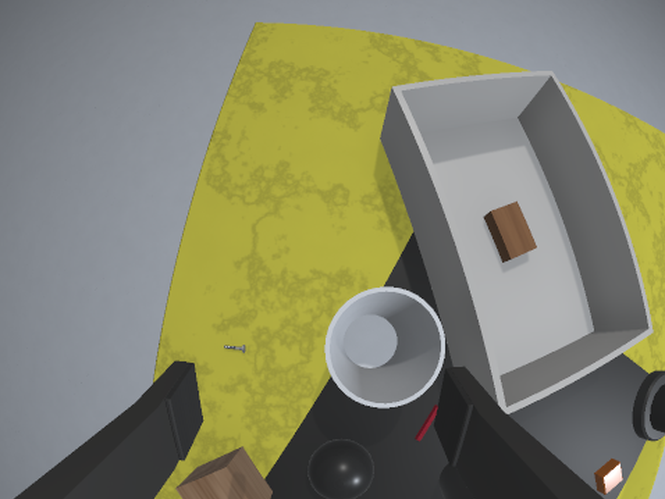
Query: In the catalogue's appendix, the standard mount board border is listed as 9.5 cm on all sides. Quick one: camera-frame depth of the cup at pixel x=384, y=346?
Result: About 30.8 cm.
